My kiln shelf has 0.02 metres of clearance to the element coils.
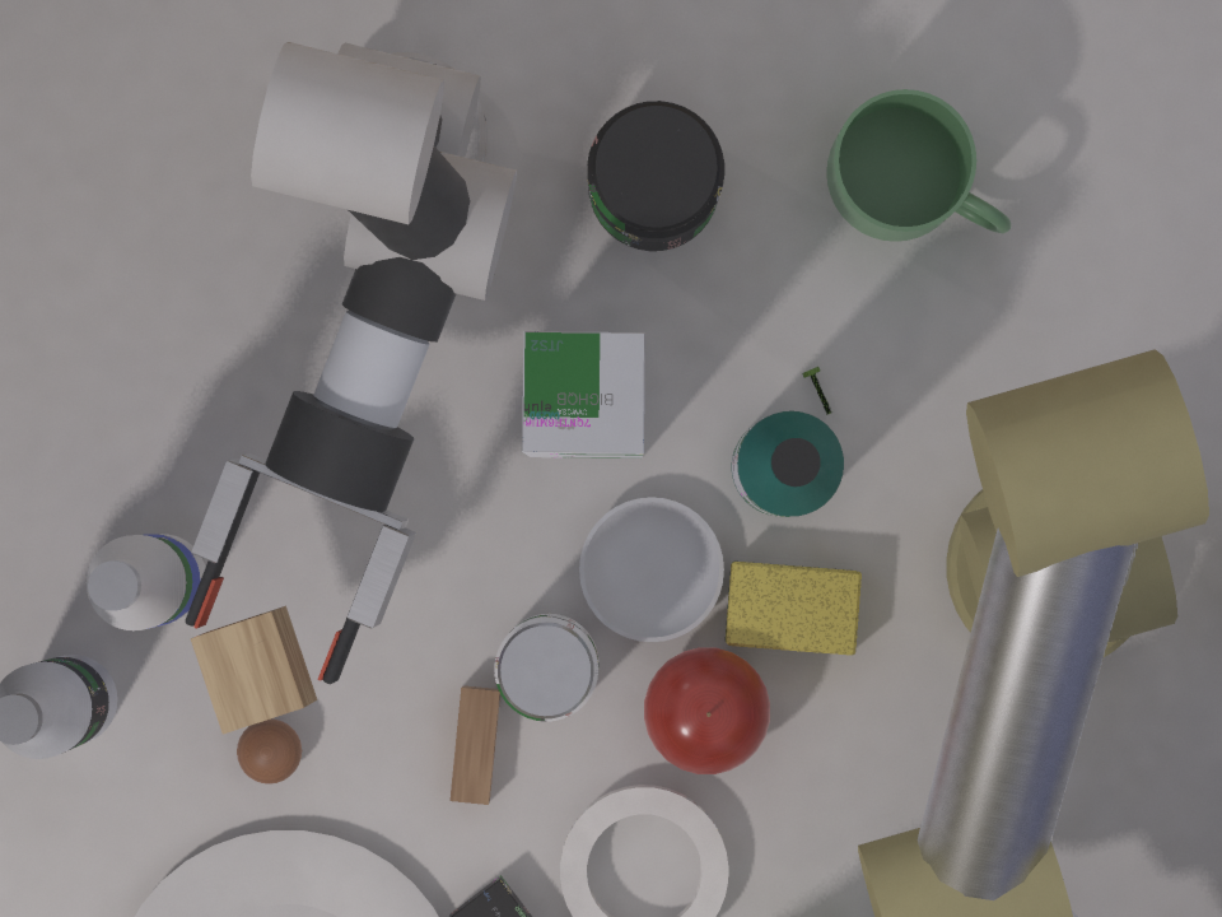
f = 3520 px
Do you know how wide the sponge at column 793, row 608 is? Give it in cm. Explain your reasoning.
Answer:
Distance ≈ 231.1 cm
Opposite edges: (790, 650), (796, 565)
Apparent size = √((796 − 790)² + (650 − 565)²) = 85 px
Actual size = distance × apparent size / focal length = 231.1 × 85 / 3520 = 5.6 cm
